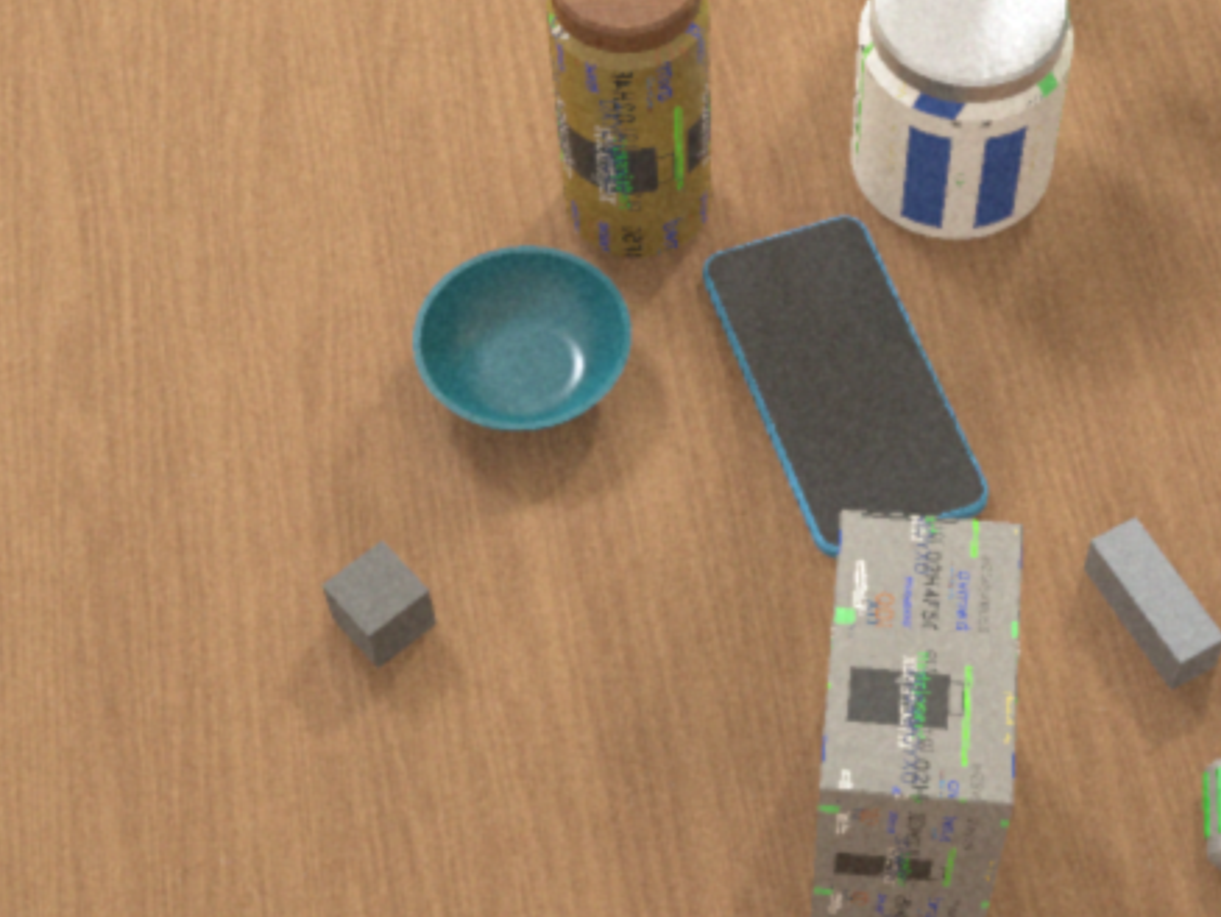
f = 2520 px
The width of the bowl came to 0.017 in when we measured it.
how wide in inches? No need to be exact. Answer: I think there's been a mix-up: it looks like 3 in, not 0.017 in.
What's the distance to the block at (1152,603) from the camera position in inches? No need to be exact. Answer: roughly 38 in
